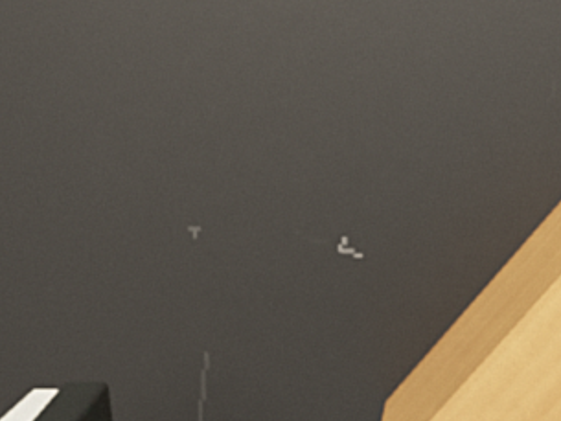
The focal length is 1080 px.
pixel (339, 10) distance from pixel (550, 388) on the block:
7.3 cm
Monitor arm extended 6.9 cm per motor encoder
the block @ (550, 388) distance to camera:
16.5 cm
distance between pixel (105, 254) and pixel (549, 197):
8.3 cm
